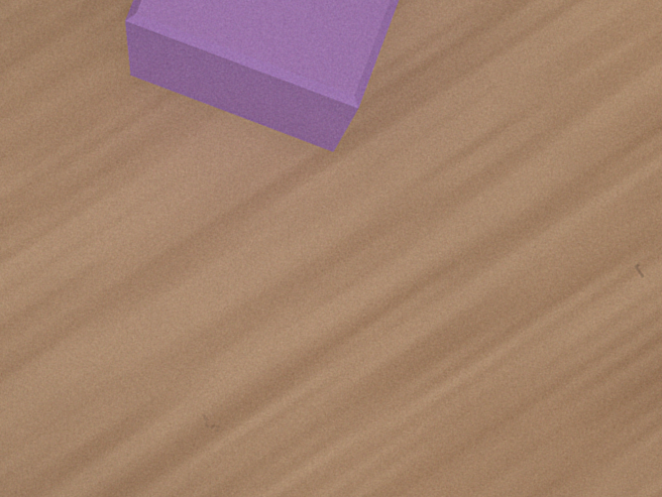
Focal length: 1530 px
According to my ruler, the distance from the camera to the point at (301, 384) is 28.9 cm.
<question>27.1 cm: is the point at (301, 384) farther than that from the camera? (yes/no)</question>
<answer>Yes.</answer>
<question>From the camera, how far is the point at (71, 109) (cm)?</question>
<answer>About 29.1 cm.</answer>
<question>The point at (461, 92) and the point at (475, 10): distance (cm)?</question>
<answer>About 1.7 cm.</answer>
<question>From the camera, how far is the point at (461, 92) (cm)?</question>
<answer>About 29.9 cm.</answer>
